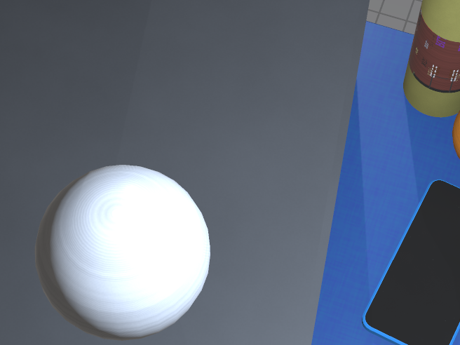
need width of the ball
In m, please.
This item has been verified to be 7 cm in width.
0.07 m

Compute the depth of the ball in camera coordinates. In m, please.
0.477 m

